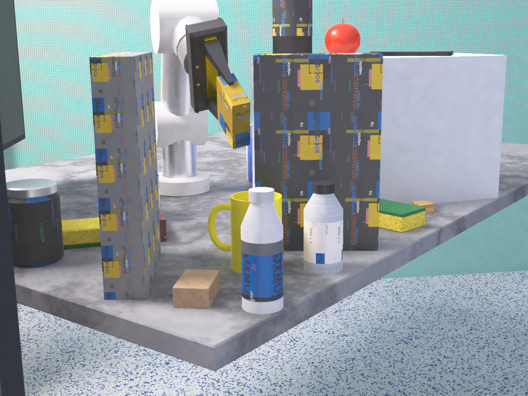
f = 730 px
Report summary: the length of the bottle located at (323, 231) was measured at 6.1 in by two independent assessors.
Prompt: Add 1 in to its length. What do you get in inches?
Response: 7.1

